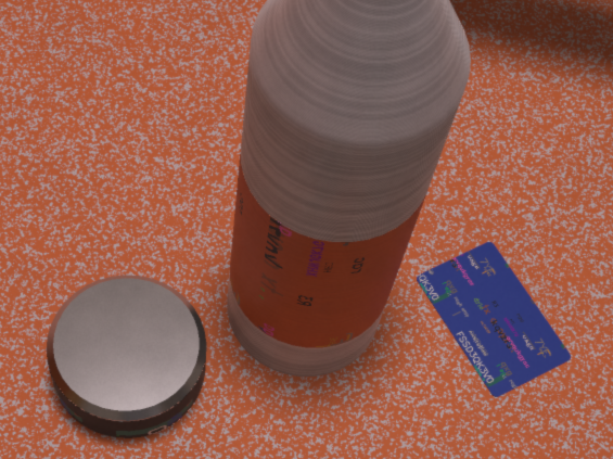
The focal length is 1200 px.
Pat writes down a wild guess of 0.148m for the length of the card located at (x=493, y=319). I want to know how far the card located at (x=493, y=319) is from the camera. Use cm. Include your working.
True size ≈ 8.4 cm
Opposite edges: (454, 259), (533, 377)
Size in the image = √((533 − 454)² + (377 − 259)²) = 142 px
Distance = focal length × true size / size in the image = 1200 × 8.4 / 142 = 71.0 cm
